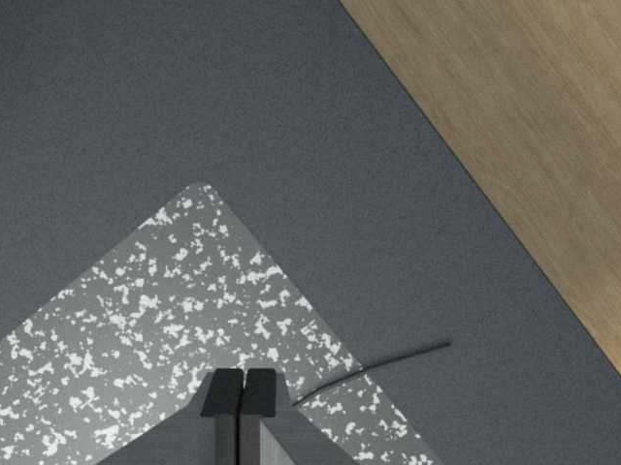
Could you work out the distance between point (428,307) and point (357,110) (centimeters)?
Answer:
15.4 centimeters.
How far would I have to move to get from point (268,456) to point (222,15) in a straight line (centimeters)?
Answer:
31.5 centimeters.
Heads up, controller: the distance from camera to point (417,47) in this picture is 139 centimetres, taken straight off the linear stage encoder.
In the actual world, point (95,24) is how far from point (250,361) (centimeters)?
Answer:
28.2 centimeters.
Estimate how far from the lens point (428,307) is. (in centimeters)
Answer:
44.6 centimeters.
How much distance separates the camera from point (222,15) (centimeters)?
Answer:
39.7 centimeters.
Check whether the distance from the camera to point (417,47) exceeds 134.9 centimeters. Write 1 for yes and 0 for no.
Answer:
1
